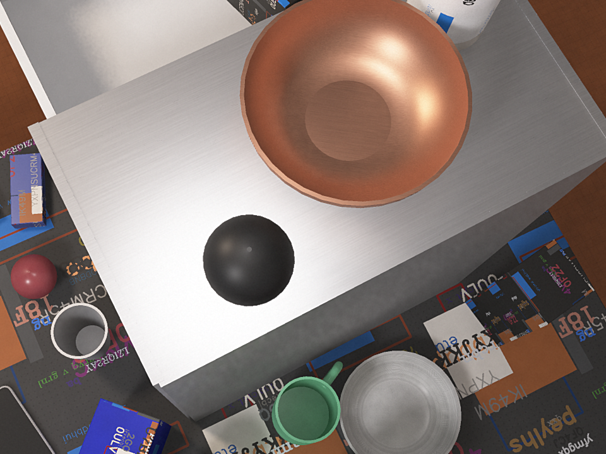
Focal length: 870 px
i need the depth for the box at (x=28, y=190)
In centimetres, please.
113.6 cm
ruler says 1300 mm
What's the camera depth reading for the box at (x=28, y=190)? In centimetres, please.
130 cm
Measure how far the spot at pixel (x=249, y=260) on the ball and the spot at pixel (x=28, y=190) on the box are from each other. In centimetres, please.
75.3 cm
